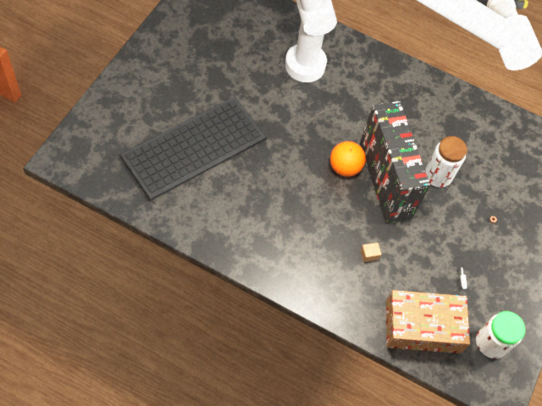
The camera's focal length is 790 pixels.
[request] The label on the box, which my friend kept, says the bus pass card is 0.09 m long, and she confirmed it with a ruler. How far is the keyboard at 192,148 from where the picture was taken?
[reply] It's about 1.74 m away.
